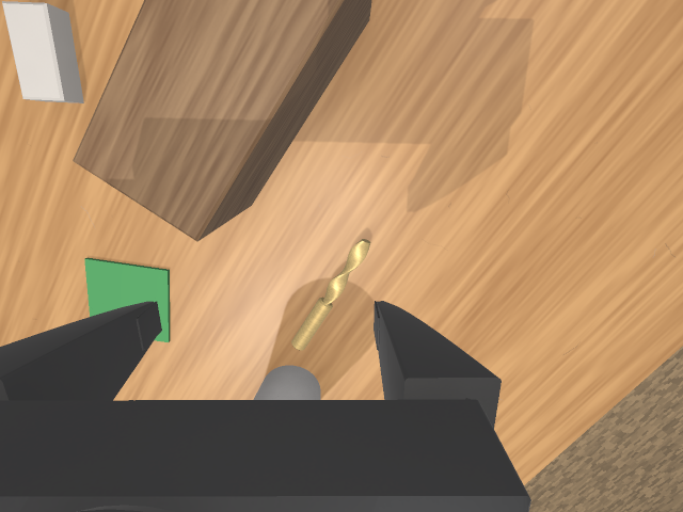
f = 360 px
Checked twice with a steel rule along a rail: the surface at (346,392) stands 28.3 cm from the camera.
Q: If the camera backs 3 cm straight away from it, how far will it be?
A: 31.3 cm
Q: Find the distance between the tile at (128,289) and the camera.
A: 25.9 cm
